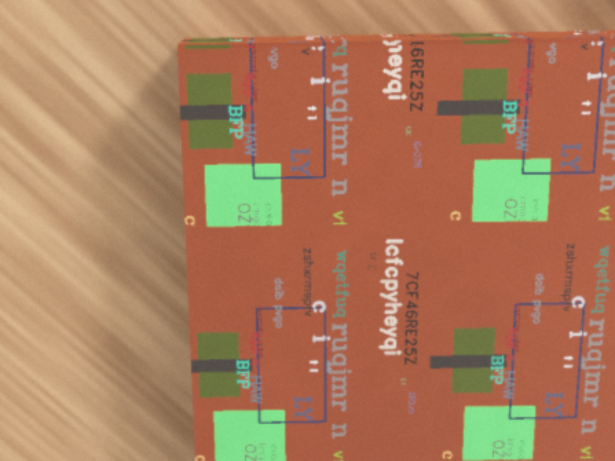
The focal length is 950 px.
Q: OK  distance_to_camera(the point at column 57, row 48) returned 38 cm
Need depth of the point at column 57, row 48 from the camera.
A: 38 cm from the camera.
